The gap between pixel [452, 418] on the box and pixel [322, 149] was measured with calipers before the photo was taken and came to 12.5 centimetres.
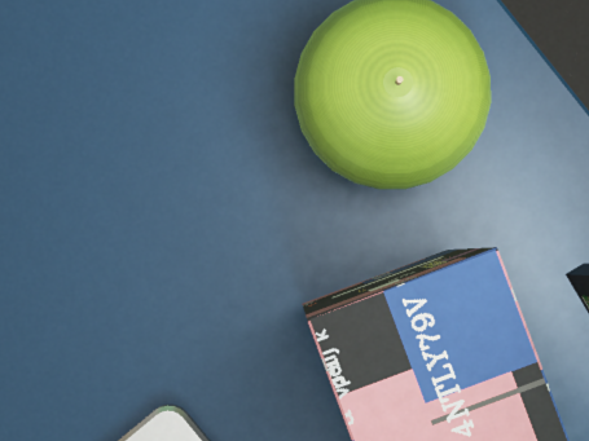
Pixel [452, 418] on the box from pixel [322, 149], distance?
12.5 centimetres
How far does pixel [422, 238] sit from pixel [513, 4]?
72.3 centimetres
